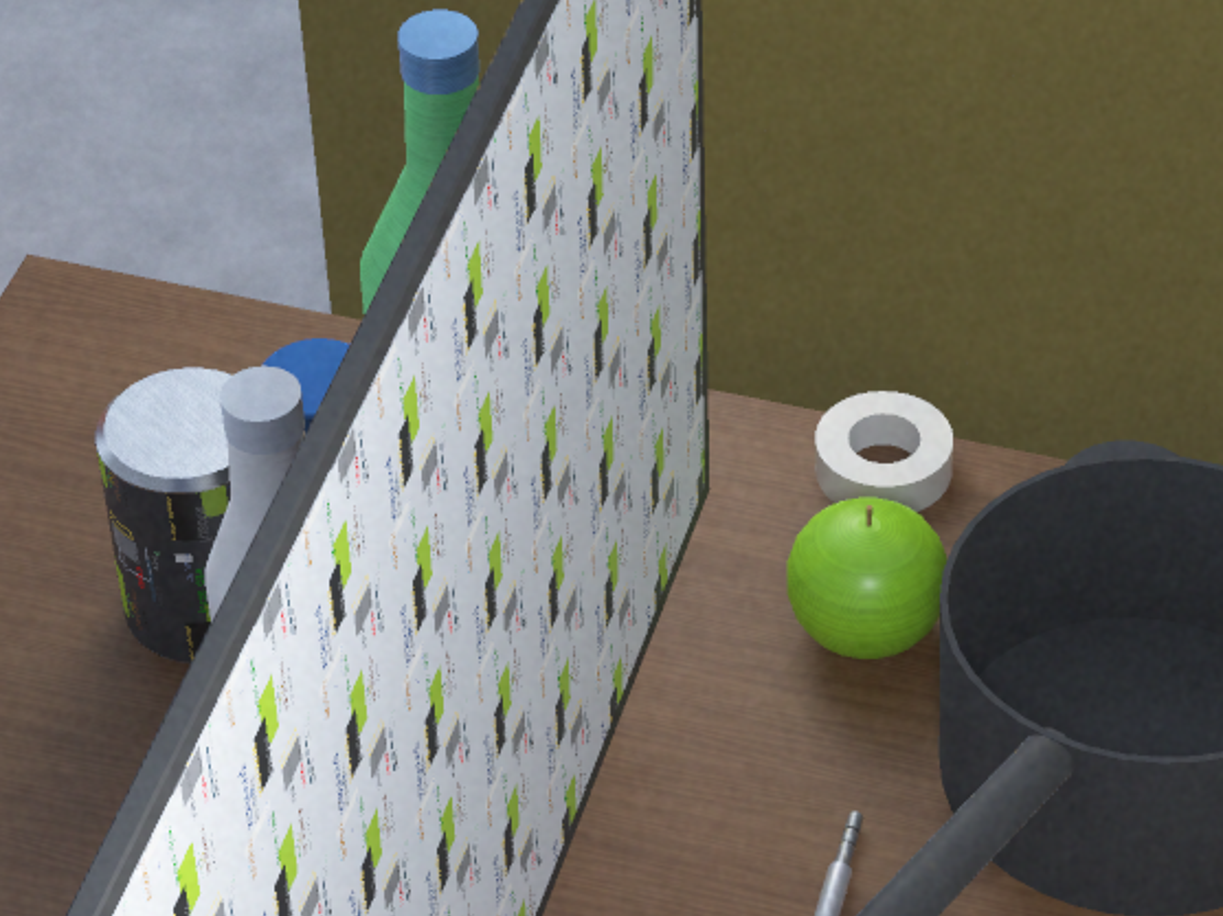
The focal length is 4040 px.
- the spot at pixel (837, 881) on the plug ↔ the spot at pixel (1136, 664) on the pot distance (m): 0.18
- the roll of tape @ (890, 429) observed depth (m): 1.79
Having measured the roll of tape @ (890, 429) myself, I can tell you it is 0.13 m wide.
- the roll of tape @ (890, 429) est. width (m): 0.13
